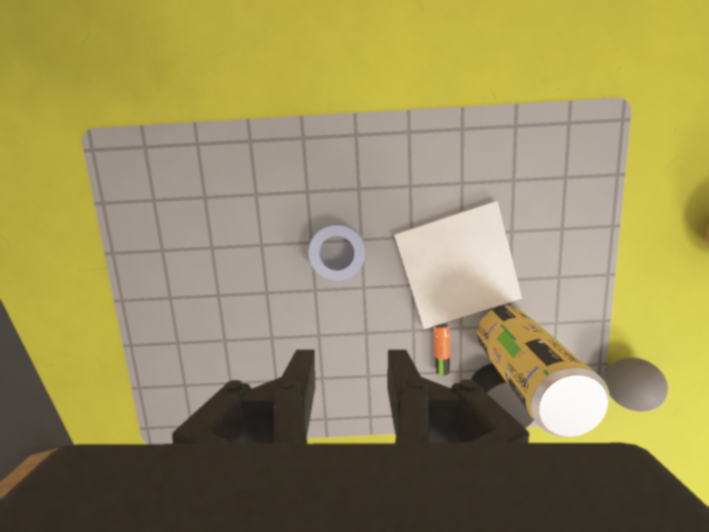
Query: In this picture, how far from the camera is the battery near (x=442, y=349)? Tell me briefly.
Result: Close to 15.5 in.
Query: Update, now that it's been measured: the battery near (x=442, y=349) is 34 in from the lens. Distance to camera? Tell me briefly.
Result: 34 in, going by the figure you gave.
